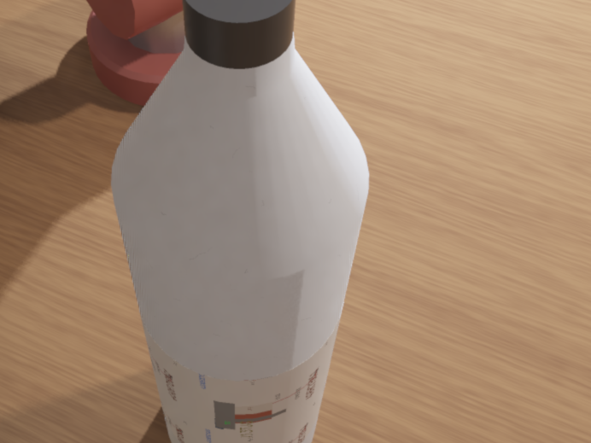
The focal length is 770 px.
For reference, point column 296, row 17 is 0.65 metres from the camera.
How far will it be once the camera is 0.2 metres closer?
0.45 metres.

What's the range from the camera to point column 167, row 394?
0.351 metres.

